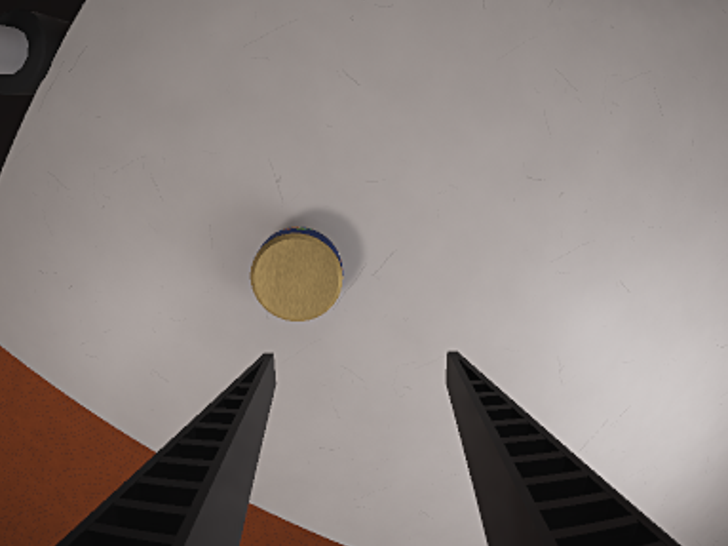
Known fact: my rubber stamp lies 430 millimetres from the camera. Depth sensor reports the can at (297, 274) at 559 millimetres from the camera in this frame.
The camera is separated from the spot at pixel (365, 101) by 546 millimetres.
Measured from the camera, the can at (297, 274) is 559 millimetres away.
